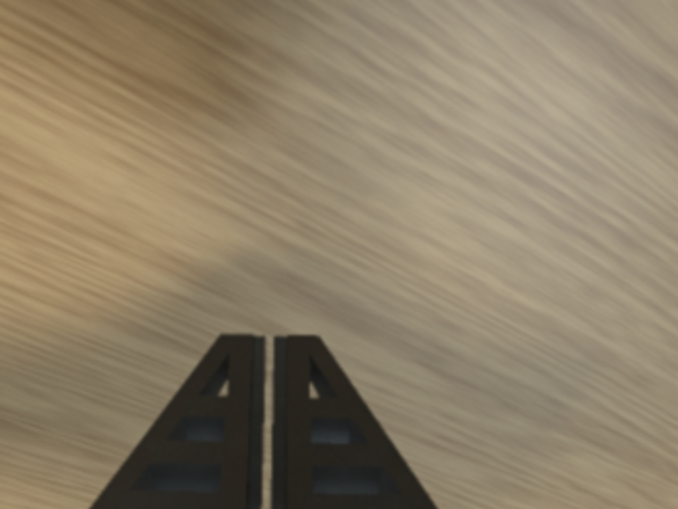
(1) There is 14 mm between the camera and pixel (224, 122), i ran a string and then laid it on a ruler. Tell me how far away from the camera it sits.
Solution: About 13.7cm, going by the photo. Is 14 mm a typo?
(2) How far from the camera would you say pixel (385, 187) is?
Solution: 14.9cm
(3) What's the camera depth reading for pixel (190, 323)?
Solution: 17.9cm
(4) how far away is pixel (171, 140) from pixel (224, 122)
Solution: 1cm
